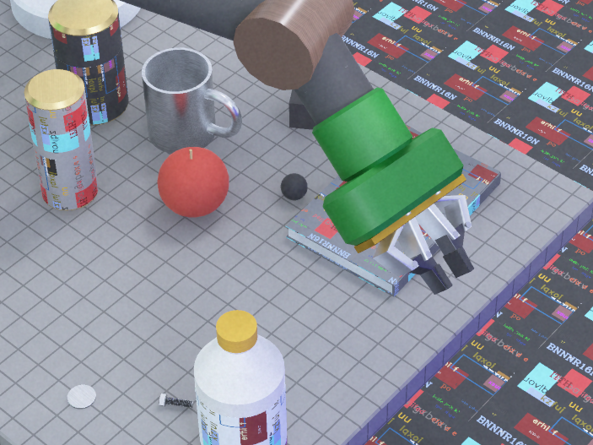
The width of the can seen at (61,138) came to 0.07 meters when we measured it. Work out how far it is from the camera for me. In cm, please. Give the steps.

Real span ≈ 7.0 cm (given)
Edges: (33, 144), (91, 135)
Span in the image = sqrt((91 - 33)^2 + (144 - 135)^2) = 59 px
Focal length ≈ 1600 px
Depth = focal length * real span / span in the image = 1600 * 7.0 / 59 = 189.8 cm
